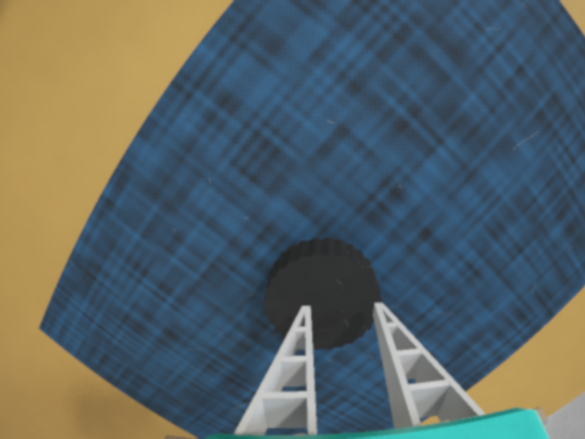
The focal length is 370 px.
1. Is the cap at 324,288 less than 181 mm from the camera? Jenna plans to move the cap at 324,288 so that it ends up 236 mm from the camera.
Yes.
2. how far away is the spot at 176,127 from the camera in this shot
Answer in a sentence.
The spot at 176,127 is at a depth of 146 mm.
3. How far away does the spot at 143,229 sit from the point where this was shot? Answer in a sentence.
The camera sees the spot at 143,229 at a depth of 164 mm.
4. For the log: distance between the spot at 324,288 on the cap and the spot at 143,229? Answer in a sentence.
The vector from the spot at 324,288 on the cap to the spot at 143,229 has a length of 89 mm.
